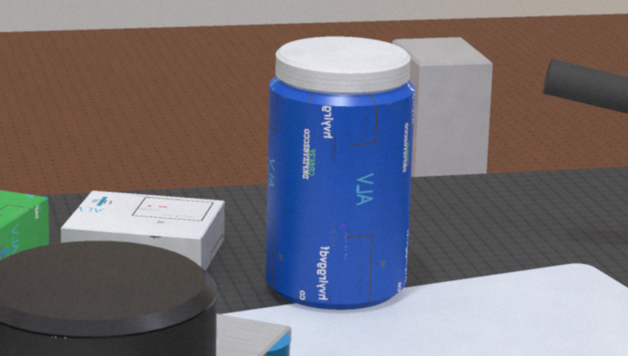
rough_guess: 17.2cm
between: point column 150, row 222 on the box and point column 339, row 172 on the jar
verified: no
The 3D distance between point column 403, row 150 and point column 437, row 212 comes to 19.3cm.
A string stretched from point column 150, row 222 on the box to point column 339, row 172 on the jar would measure 14.6cm.
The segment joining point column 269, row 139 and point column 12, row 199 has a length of 15cm.
